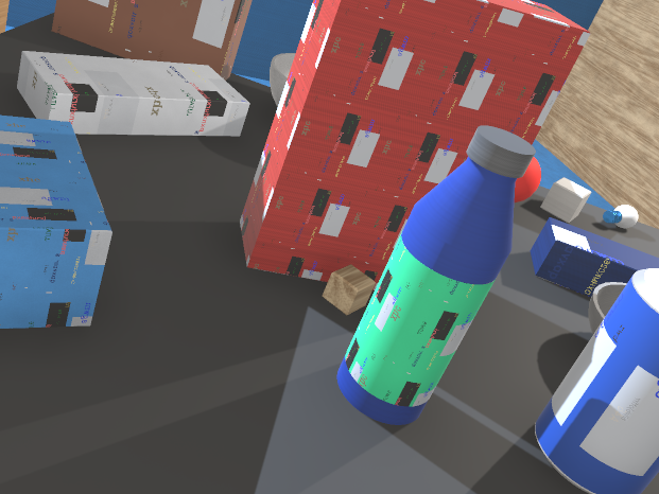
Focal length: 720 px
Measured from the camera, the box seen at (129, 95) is 59.4 cm away.
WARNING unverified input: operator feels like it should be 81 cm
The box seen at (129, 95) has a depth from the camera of 59.4 cm.
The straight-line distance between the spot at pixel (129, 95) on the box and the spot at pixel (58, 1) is 23.6 cm.
